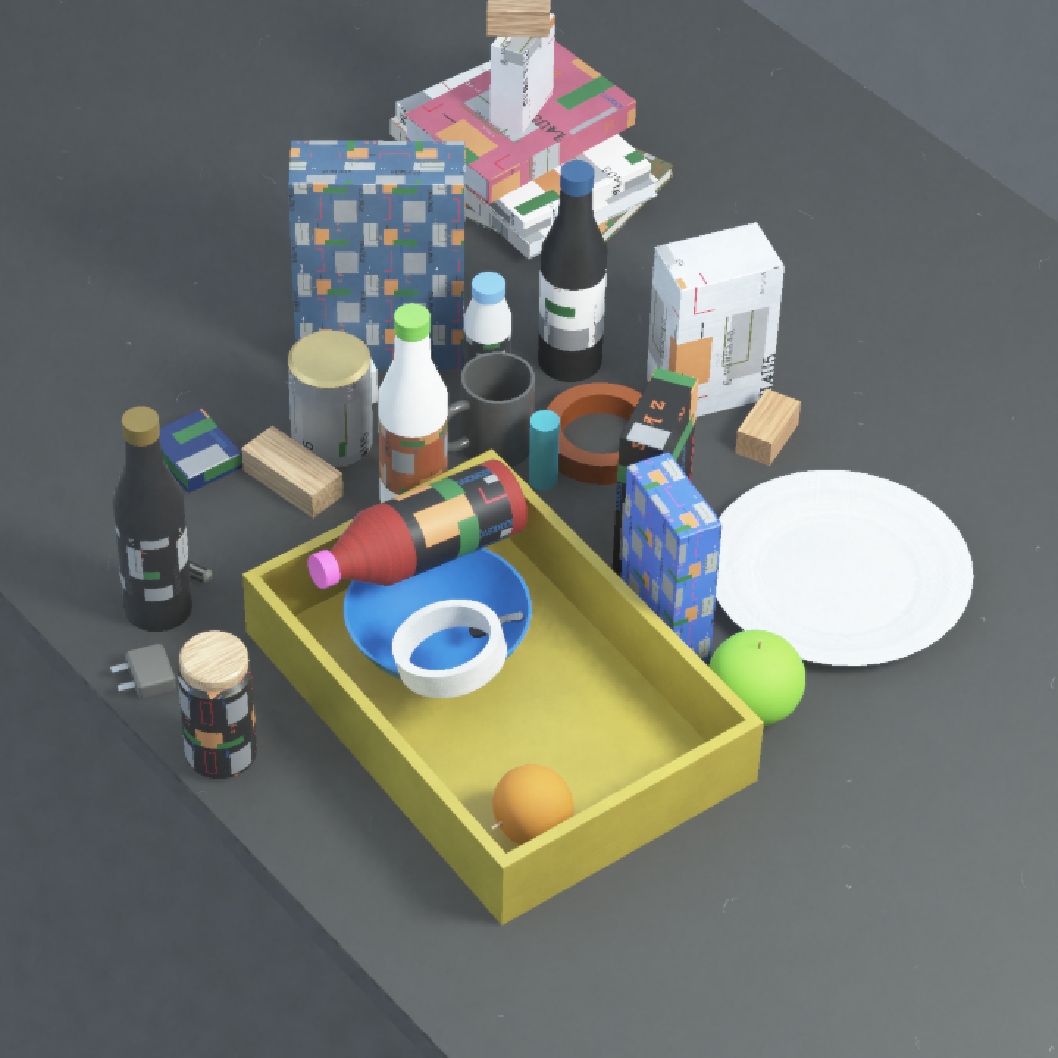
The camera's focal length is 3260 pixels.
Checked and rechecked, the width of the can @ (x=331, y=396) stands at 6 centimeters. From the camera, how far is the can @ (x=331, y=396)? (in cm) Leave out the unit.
240

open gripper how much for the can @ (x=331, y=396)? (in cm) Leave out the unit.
6

